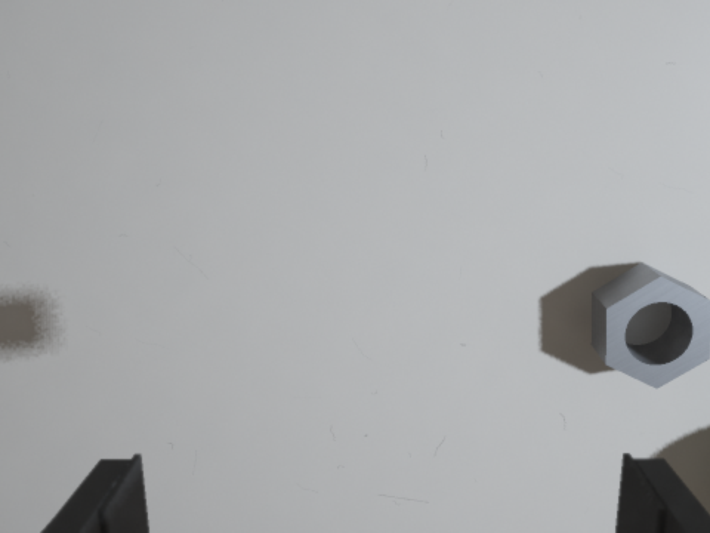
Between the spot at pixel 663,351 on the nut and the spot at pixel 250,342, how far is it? about 0.136 m
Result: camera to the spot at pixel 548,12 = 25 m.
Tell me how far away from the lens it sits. Roughly 0.207 m. The 25 m figure must have the wrong number or unit.
